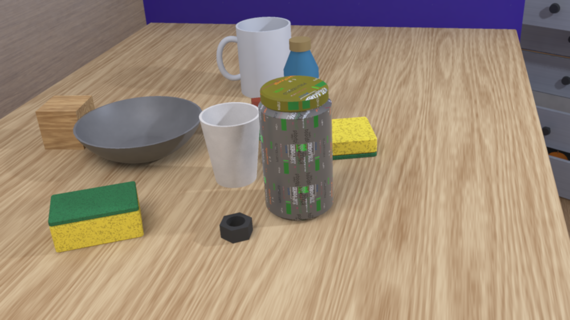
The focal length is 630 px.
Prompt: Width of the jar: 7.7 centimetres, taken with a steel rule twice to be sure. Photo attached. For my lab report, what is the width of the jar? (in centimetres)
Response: 7.7 centimetres

